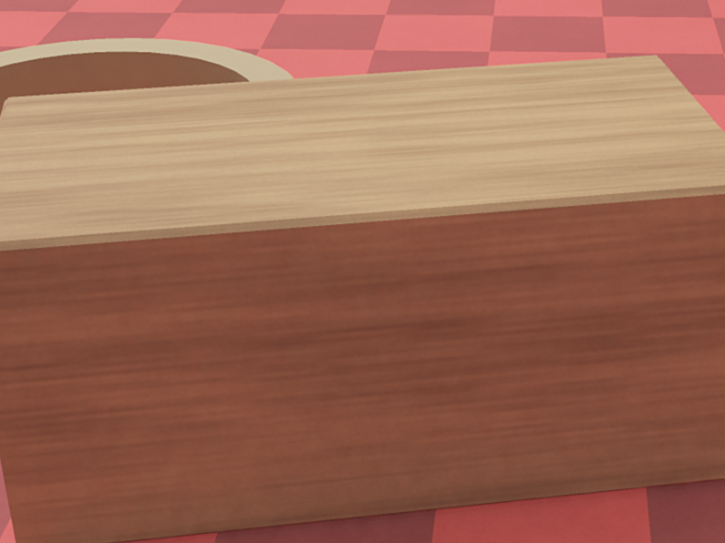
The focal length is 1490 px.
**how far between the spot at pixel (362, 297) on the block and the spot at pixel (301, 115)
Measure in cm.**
approximately 4.2 centimeters

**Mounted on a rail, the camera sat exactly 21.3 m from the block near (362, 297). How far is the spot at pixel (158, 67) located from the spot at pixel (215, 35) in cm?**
approximately 8.7 centimeters

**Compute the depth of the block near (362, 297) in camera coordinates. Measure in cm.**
I think there's been a mix-up: it looks like 21.3 centimeters, not 21.3 m.

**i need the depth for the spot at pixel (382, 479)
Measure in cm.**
approximately 22.8 centimeters

